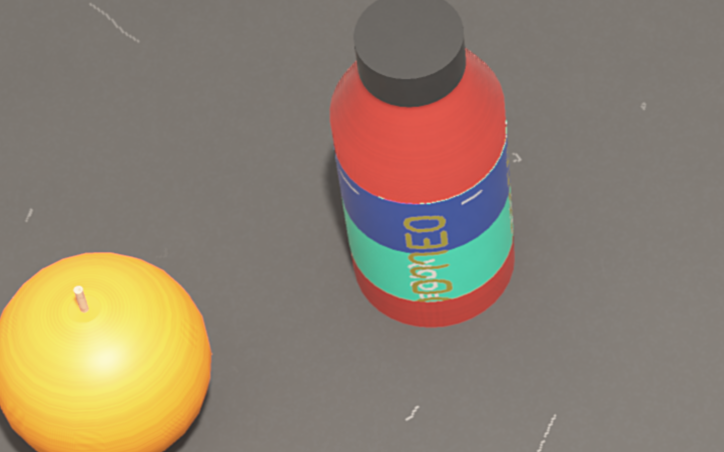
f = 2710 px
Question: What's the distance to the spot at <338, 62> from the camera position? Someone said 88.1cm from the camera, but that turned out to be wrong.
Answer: 87.3cm

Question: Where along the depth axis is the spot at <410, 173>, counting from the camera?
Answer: 74.9cm

